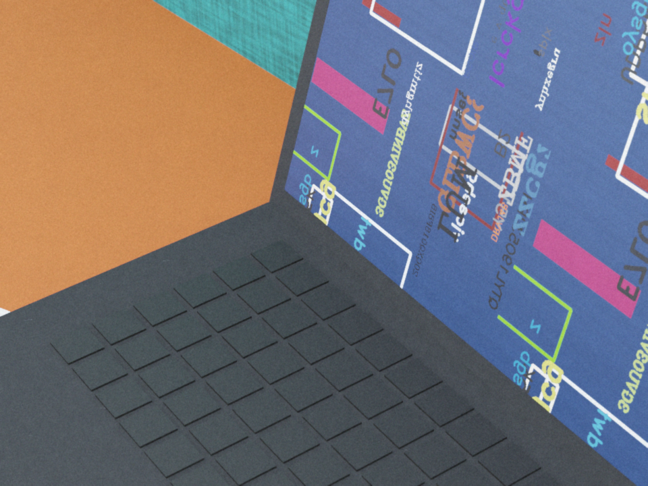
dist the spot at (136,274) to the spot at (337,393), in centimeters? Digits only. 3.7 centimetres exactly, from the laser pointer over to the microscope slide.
11.3

